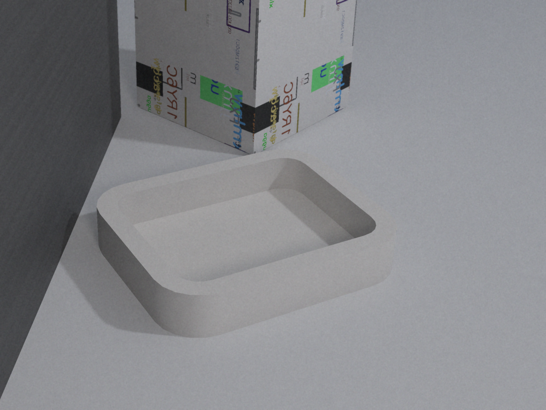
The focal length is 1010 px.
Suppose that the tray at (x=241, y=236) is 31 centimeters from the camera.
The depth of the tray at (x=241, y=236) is 31 centimeters.
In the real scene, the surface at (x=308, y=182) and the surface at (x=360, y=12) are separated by 19 centimeters, point to point.
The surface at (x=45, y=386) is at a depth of 25 centimeters.
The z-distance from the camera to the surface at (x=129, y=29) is 46 centimeters.
